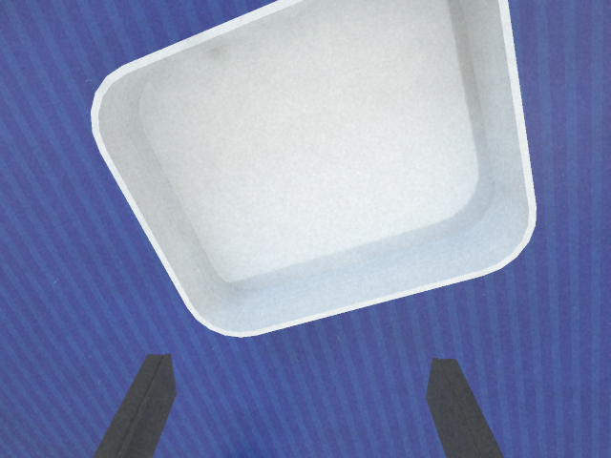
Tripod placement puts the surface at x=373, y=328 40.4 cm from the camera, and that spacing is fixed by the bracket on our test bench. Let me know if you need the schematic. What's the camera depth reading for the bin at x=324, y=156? 33.1 cm.
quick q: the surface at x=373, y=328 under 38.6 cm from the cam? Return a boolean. False
